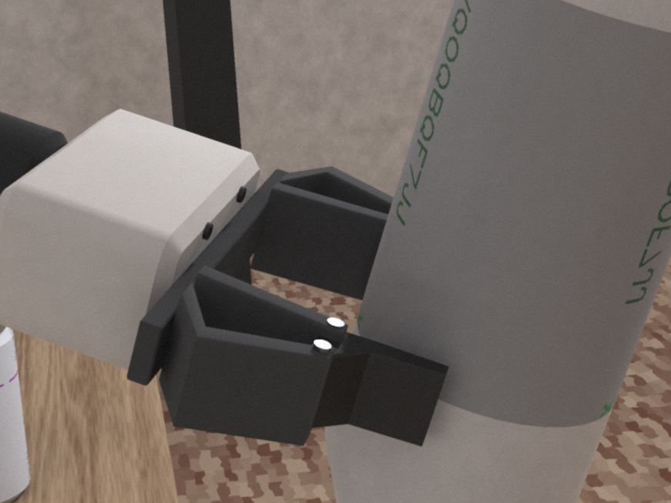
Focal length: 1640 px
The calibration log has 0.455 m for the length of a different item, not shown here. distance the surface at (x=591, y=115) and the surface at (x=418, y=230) Somewhere around 0.058 m.
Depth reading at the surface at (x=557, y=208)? About 0.406 m from the camera.
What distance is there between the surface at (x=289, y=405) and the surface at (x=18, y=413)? My estimate is 0.741 m.
